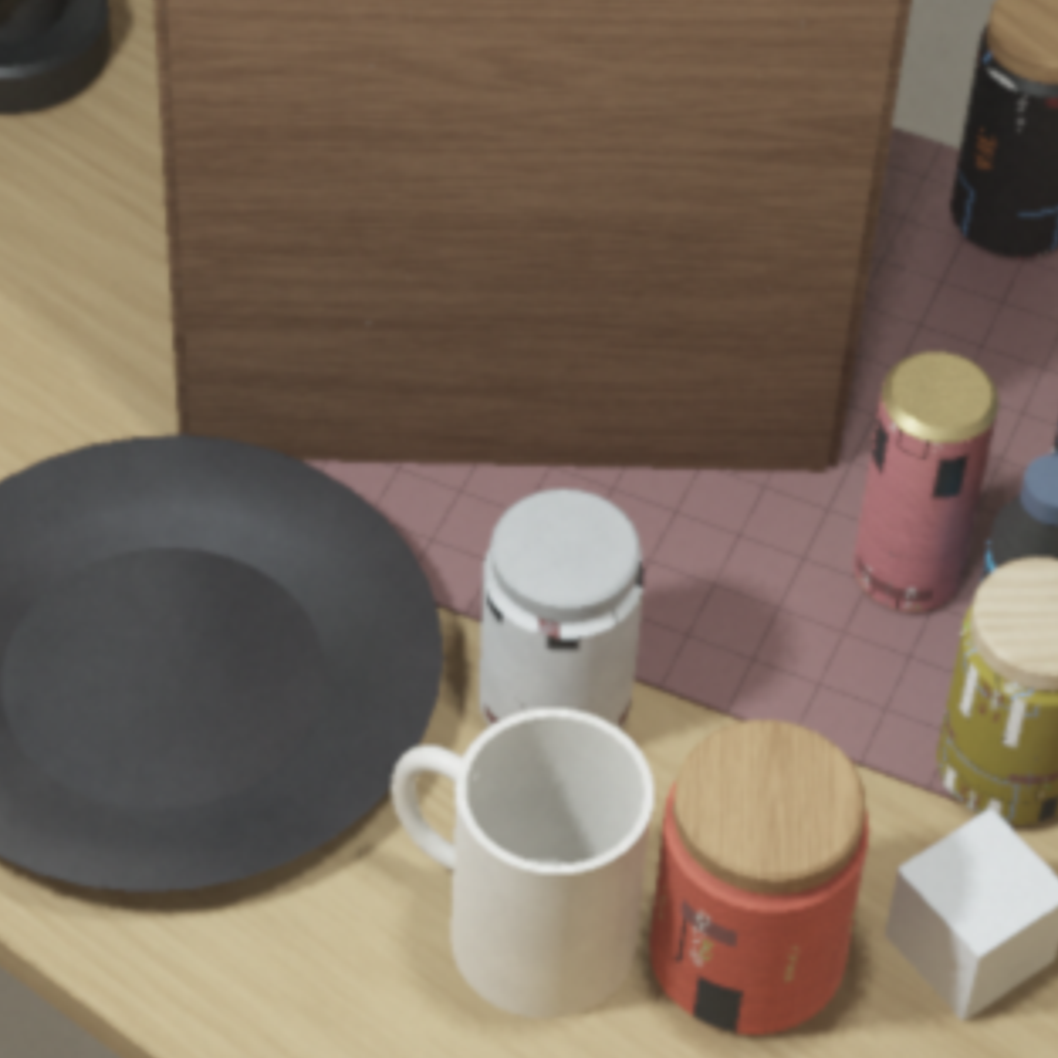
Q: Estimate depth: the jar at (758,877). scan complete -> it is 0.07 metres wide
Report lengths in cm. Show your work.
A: True size = 7.0 cm (given)
Endpoints: (661, 864), (855, 889)
Apparent size = sqrt((855 - 661)^2 + (889 - 864)^2) = 196 px
Focal length: about 3600 px
Depth = focal length * true size / apparent size = 3600 * 7.0 / 196 = 128.6 cm
